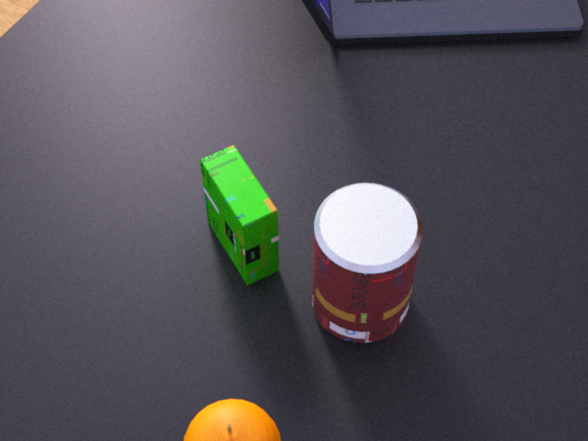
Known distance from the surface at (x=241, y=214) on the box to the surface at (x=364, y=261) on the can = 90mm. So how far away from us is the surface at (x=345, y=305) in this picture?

614mm.

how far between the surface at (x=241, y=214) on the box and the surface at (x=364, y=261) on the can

90mm.

